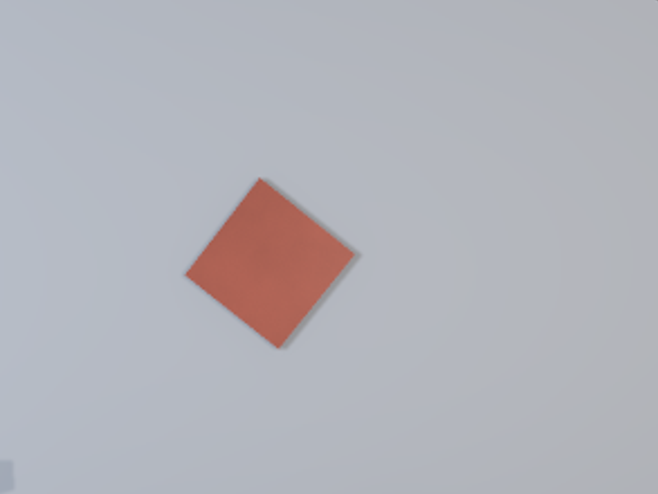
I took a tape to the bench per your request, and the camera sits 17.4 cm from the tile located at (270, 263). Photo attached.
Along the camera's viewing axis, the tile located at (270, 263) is 17.4 cm out.
